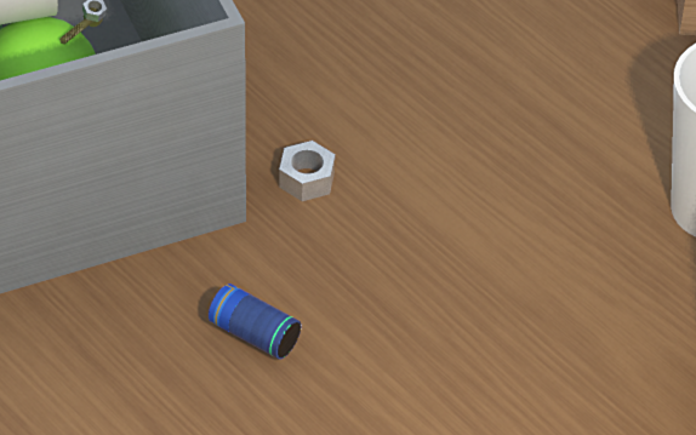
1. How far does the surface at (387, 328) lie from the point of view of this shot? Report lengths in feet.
5.3 ft
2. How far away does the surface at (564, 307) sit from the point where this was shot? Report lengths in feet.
5.3 ft
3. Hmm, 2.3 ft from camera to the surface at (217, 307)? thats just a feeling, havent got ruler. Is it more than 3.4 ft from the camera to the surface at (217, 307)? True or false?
True
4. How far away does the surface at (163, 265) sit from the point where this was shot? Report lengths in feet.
5.4 ft
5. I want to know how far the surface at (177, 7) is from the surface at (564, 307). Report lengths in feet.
1 ft
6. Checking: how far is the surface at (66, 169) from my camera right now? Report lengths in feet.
5.1 ft
